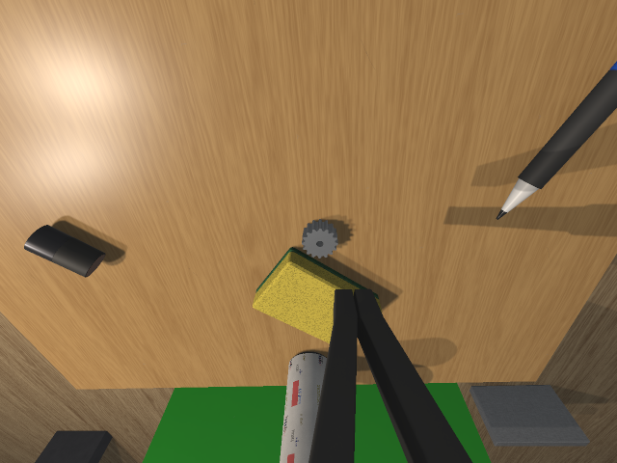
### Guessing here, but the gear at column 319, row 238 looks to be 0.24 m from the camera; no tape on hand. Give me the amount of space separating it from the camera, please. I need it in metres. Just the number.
0.23

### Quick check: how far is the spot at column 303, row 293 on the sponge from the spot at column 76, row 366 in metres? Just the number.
0.35

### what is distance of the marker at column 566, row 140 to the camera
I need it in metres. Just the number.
0.18

